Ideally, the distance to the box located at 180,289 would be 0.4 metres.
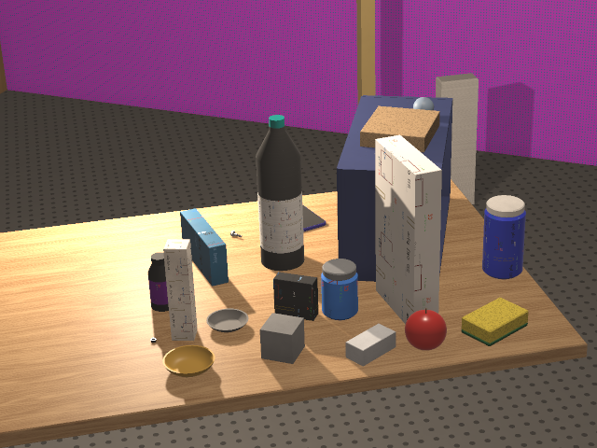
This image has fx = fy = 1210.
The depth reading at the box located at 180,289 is 2.2 metres.
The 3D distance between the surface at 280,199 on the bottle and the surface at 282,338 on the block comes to 0.4 metres.
